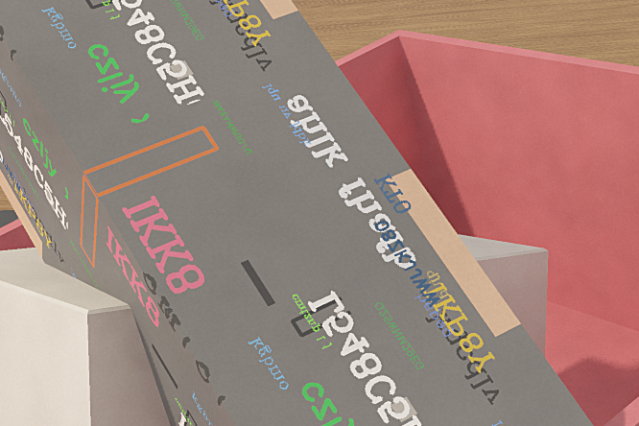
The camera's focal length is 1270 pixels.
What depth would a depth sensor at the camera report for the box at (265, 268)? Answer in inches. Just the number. 11.1
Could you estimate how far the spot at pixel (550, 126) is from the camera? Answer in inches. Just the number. 20.2
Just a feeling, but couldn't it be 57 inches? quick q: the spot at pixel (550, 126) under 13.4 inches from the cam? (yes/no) No
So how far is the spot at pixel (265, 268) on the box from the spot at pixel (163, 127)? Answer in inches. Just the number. 1.7
